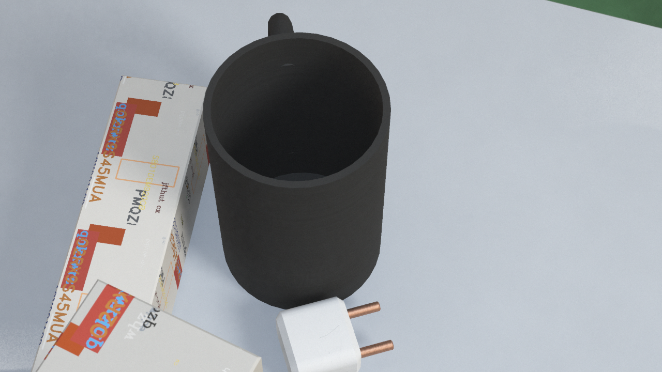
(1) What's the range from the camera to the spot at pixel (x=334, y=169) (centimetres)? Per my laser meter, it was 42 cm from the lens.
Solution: 42 cm, as you mentioned.
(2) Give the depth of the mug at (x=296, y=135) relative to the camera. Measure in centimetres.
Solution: Depth: 40.7 cm.
